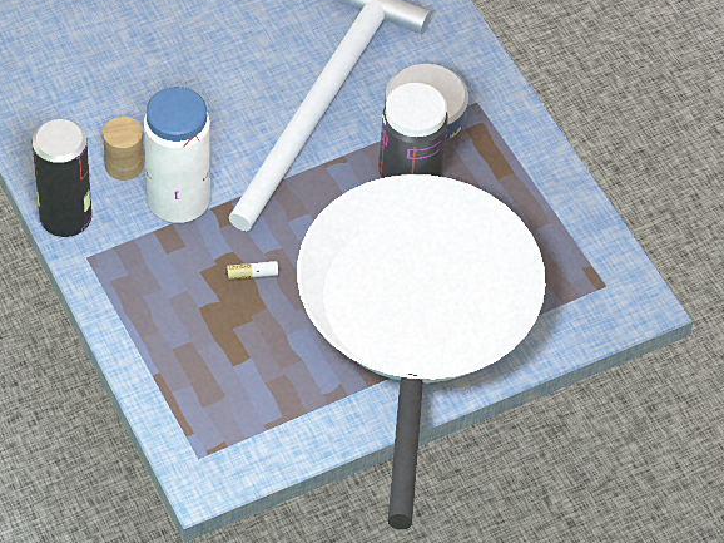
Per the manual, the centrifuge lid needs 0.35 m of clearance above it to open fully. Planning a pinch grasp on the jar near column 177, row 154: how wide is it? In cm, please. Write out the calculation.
Distance from the camera ≈ 253.3 cm
Edge pixels: (145, 154), (209, 154)
Apparent size = 209 - 145 = 64 px
Focal length ≈ 2590 px
True size = distance from the camera × apparent size / focal length = 253.3 × 64 / 2590 = 6.3 cm
